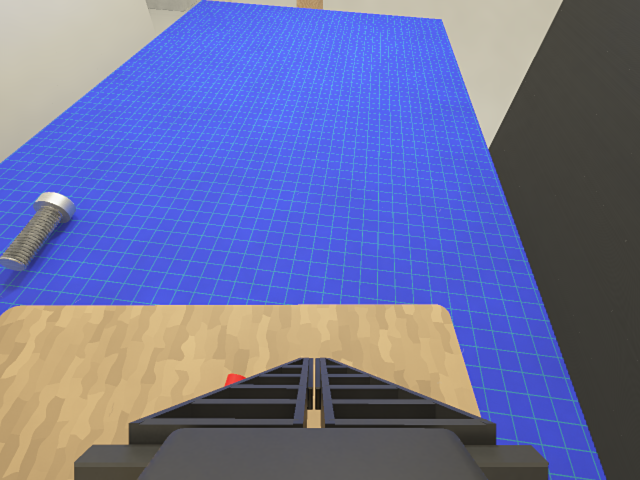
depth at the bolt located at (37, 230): 30 cm
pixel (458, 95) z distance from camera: 54 cm
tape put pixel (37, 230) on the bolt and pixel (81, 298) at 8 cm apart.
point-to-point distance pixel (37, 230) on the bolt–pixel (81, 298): 8 cm
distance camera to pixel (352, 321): 27 cm
